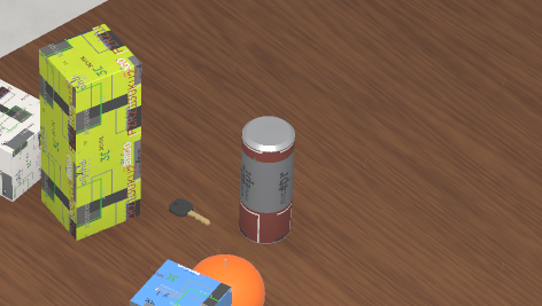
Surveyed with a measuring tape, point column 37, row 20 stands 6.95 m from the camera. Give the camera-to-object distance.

6.95 m, as you mentioned.

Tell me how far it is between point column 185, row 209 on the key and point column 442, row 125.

Straight line: 0.39 m.

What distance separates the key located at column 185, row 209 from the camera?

The depth is 4.85 m.

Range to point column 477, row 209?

4.87 m.

